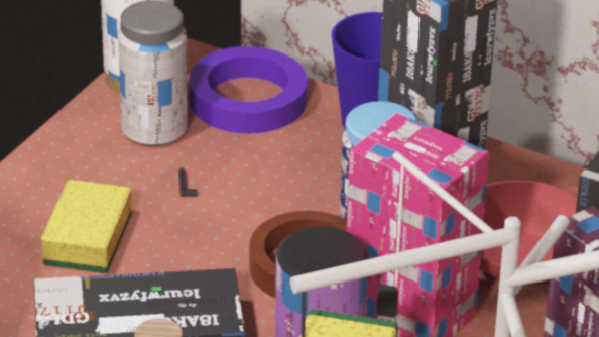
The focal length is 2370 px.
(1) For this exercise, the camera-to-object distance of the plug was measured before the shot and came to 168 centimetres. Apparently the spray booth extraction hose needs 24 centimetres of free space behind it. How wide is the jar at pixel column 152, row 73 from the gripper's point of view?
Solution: 5 centimetres
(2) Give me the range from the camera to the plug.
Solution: 168 centimetres
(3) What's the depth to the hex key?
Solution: 196 centimetres
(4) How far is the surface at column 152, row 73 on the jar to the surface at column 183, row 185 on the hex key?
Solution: 10 centimetres
